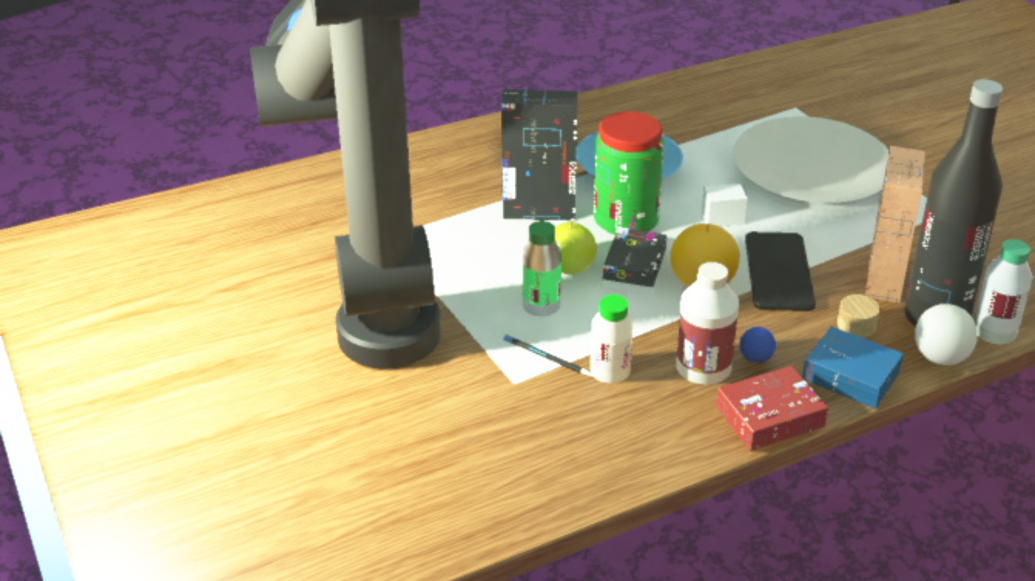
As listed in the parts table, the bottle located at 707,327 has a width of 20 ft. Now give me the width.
20 ft can't be right. It looks like about 0.2 ft.

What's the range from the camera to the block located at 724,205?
Around 5.5 ft.

